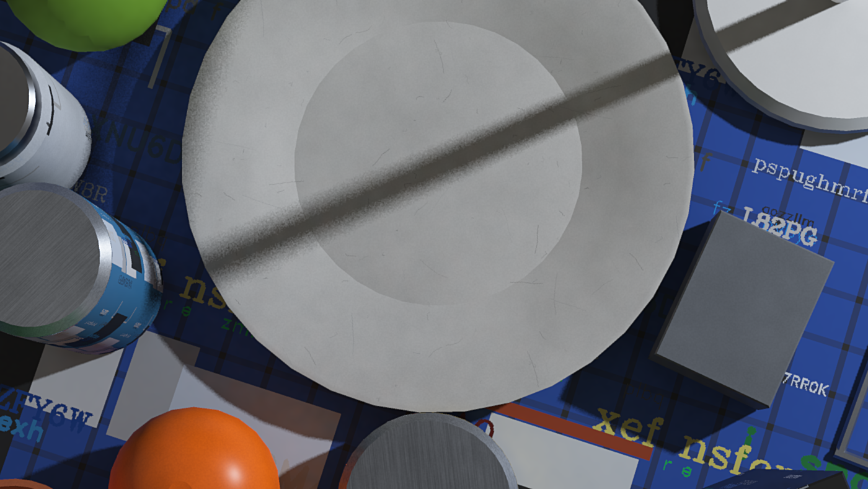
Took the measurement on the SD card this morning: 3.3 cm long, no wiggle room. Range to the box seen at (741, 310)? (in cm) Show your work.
Real size ~ 6.0 cm
Opposite edges: (681, 283), (800, 338)
Size in the image = sqrt((800 - 681)**2 + (338 - 283)**2) = 131 px
Focal length ~ 1660 px
Distance = focal length * real size / size in the image = 1660 * 6.0 / 131 = 76.0 cm
